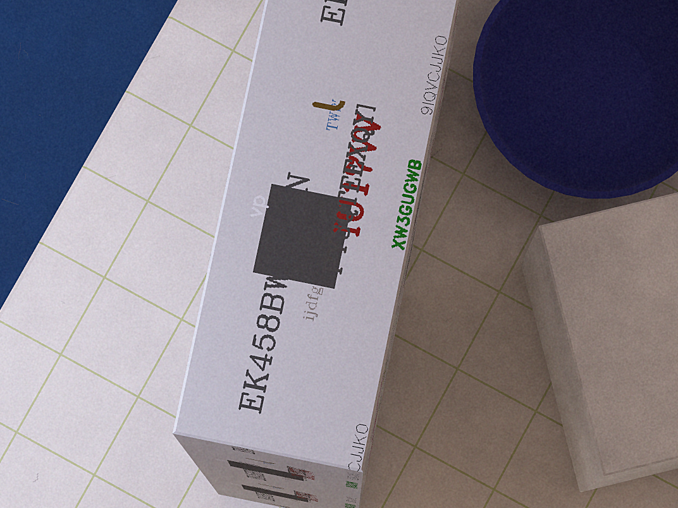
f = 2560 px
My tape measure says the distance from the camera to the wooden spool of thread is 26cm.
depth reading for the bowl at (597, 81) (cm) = 106.8
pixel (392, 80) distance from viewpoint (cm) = 77.3
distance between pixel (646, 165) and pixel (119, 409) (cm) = 23.9
